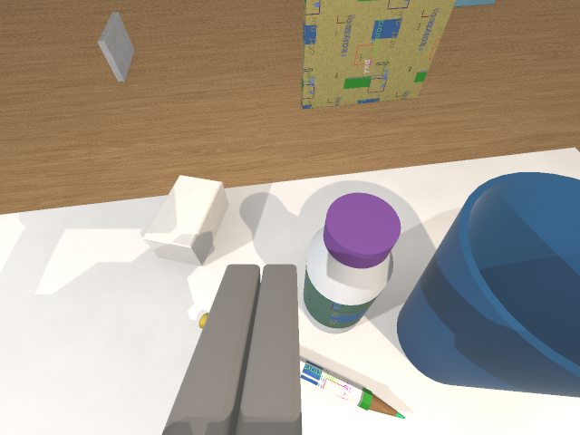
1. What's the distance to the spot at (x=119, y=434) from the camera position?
I'd say 6.2 in.
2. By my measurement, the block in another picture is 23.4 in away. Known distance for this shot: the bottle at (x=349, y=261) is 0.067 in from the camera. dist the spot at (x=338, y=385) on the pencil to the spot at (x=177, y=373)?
My estimate is 3.9 in.
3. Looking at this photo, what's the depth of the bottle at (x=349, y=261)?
Roughly 4.5 in. The 0.067 in figure must have the wrong number or unit.
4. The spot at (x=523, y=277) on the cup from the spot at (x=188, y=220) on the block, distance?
I get 8.1 in.
